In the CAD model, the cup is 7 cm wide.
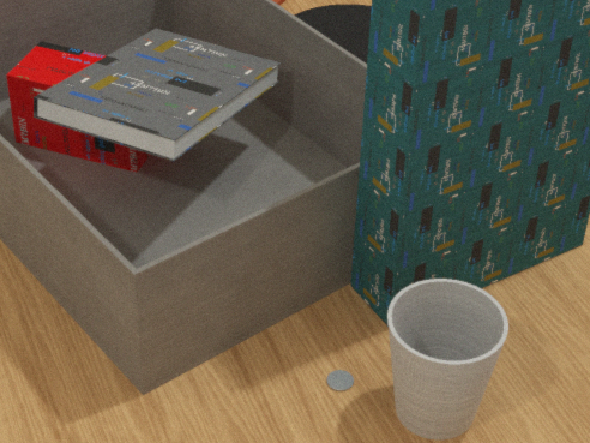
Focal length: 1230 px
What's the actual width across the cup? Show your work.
Real size = 7.0 cm (your figure)
So the width is 7.0 cm.
